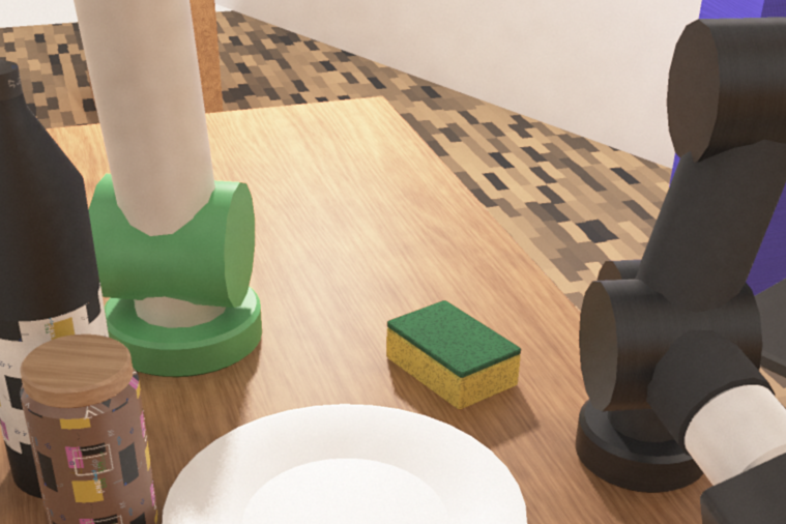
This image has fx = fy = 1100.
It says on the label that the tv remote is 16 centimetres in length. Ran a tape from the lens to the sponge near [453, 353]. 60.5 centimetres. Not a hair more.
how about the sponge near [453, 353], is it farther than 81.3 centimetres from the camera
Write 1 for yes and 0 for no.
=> 0
